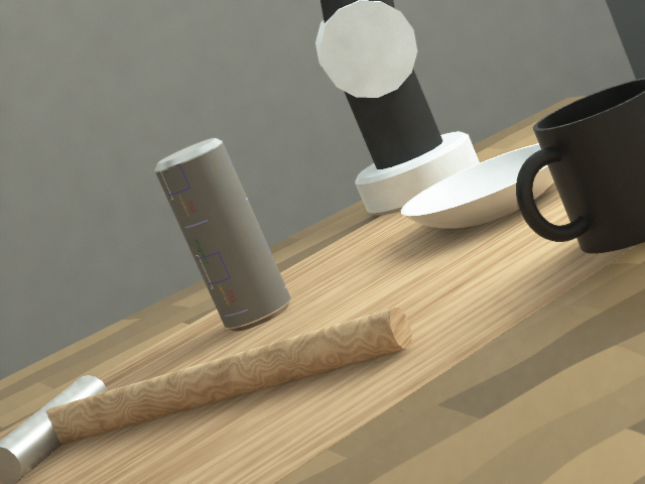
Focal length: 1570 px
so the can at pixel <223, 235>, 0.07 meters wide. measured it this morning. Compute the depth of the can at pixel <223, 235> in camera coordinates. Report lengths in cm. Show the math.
Actual span ≈ 7.0 cm, as given
Opposite edges: (191, 250), (257, 220)
Span in the image = √((257 − 191)² + (250 − 220)²) = 72 px
Depth = focal length × actual span / span in the image = 1570 × 7.0 / 72 = 152.6 cm
